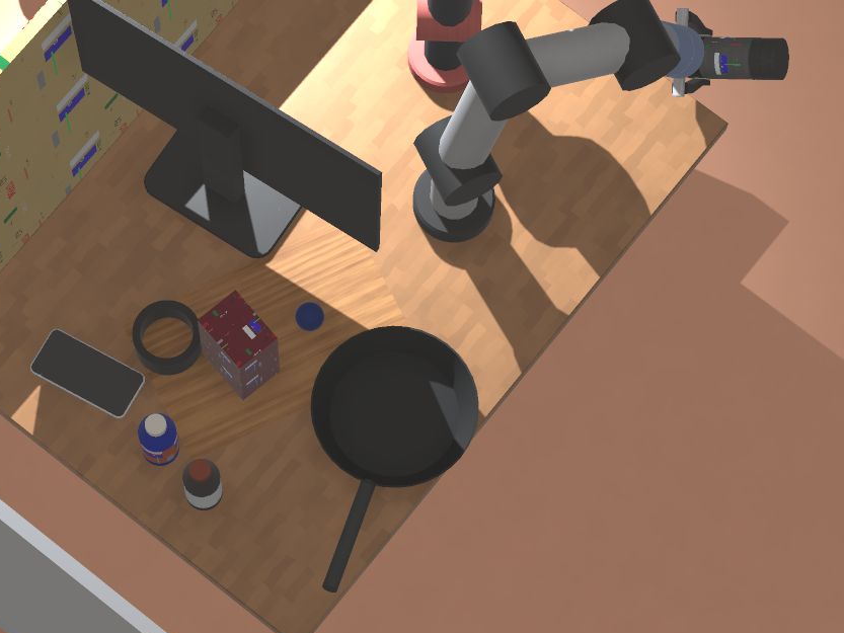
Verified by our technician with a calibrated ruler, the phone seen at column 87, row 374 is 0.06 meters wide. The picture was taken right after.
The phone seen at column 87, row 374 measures 0.06 meters across.
